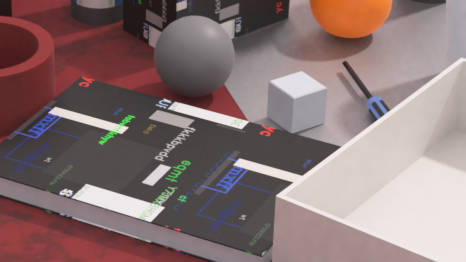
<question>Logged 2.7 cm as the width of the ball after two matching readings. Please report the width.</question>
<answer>2.7 cm</answer>
